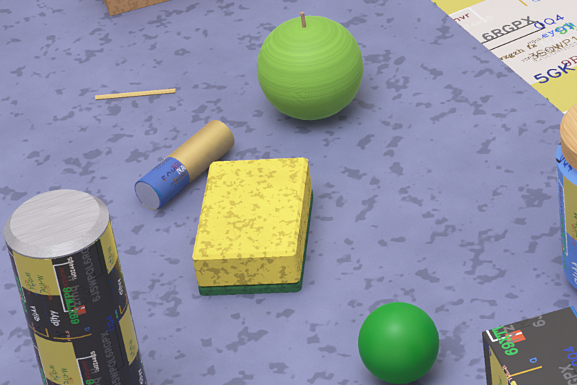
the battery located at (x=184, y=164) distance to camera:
127.2 cm
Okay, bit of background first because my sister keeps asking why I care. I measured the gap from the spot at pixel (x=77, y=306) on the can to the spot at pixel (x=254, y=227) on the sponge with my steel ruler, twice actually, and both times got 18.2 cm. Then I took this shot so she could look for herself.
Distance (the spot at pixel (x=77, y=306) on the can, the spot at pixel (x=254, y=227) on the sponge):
18.2 cm
